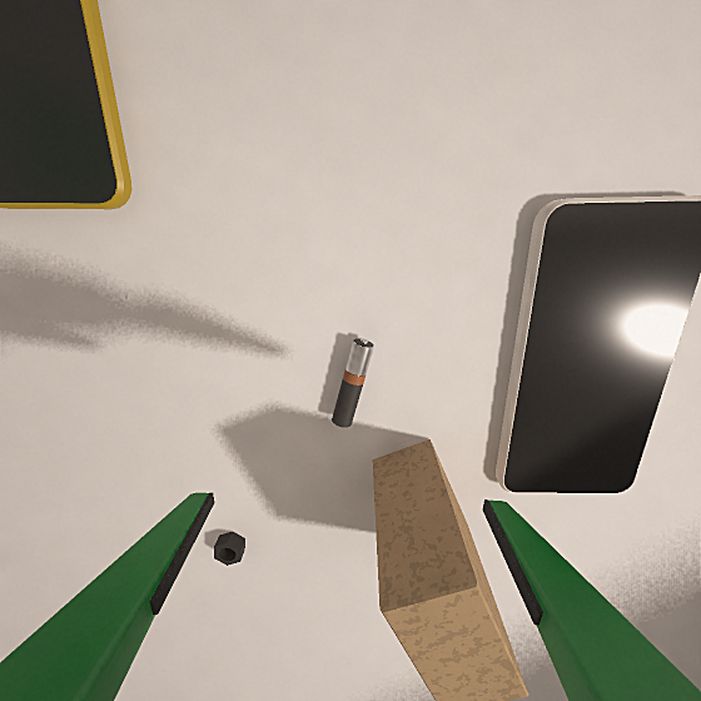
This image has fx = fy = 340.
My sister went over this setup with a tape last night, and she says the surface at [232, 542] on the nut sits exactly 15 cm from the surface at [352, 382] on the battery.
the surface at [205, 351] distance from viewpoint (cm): 20
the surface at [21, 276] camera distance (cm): 19
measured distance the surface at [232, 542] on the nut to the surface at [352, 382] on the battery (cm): 15
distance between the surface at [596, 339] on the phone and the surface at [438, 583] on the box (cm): 14
